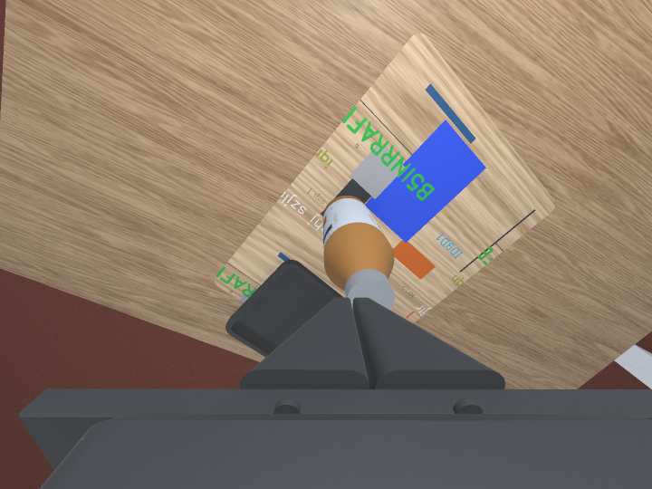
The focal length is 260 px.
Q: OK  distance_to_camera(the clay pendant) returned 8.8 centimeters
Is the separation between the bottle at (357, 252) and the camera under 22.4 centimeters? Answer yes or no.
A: Yes.
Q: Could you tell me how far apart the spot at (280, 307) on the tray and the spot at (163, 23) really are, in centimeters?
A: A string stretched from the spot at (280, 307) on the tray to the spot at (163, 23) would measure 33 centimeters.
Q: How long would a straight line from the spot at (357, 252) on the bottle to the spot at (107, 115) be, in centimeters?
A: The straight-line distance between the spot at (357, 252) on the bottle and the spot at (107, 115) is 29.9 centimeters.
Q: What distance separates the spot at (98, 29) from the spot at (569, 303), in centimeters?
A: The direct distance between the spot at (98, 29) and the spot at (569, 303) works out to 65 centimeters.
